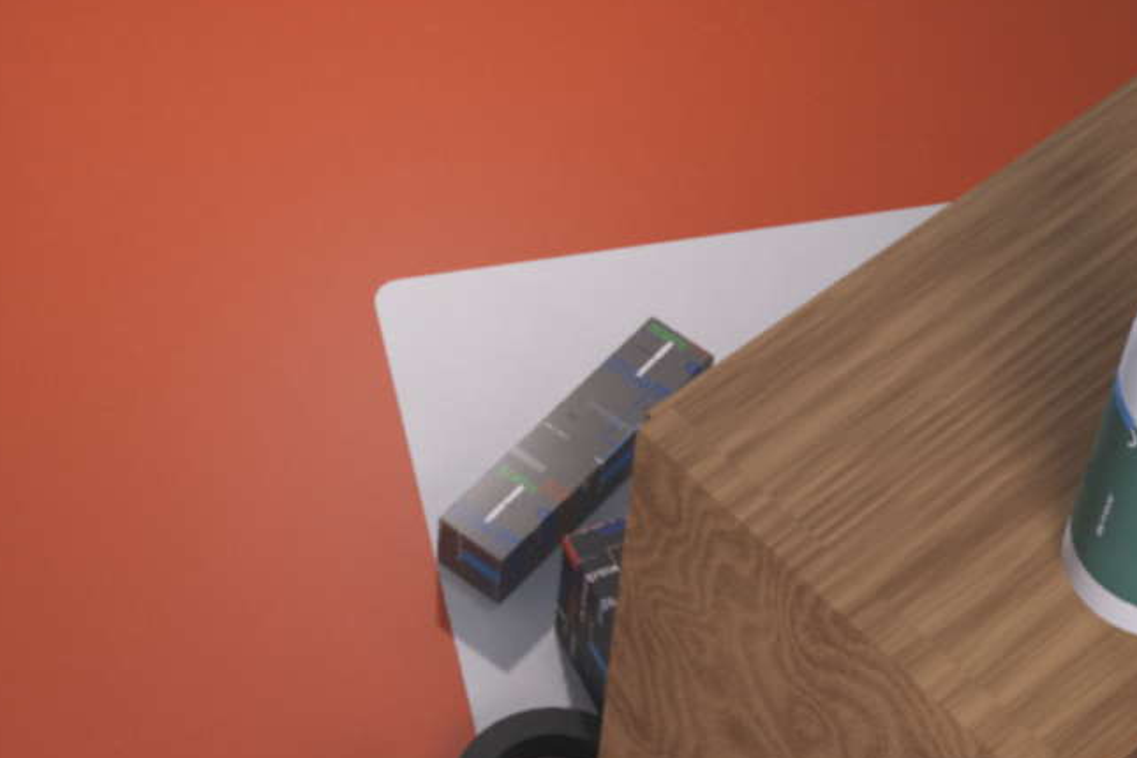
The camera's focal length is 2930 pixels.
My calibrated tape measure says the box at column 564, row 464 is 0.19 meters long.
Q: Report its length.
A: 0.19 meters
